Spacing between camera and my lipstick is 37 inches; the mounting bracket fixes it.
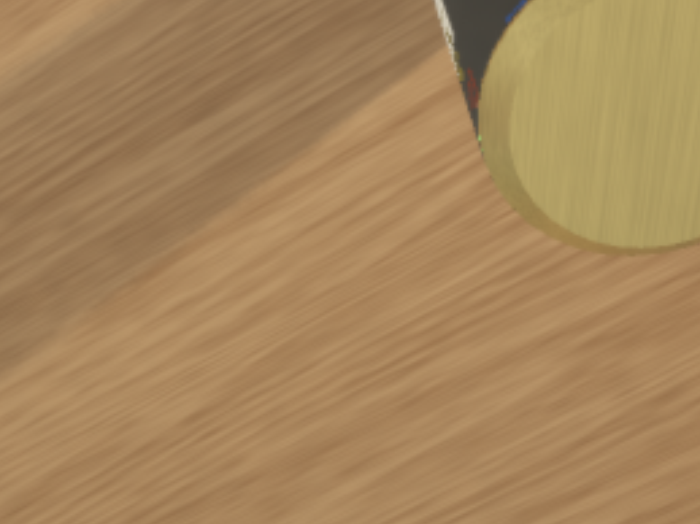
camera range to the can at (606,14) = 7.8 inches
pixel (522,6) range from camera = 7.9 inches
